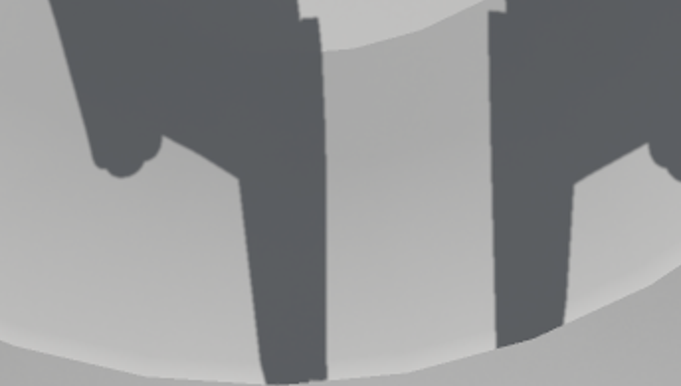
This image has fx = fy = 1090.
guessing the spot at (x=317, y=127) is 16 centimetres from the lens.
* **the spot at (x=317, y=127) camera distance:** 15.4 centimetres
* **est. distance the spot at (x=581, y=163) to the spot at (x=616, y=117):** 0.8 centimetres
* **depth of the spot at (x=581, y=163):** 14.5 centimetres
